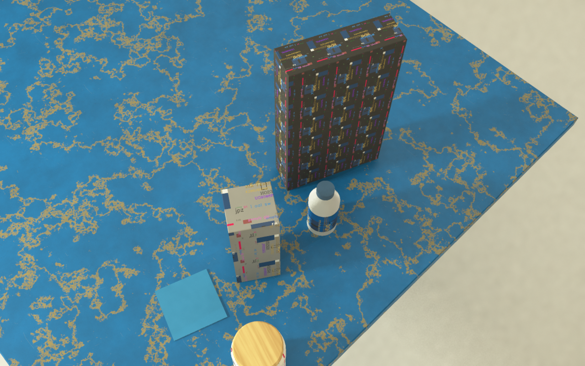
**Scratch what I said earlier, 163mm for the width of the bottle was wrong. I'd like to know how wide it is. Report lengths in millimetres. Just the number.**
51

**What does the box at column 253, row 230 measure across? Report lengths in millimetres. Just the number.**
74

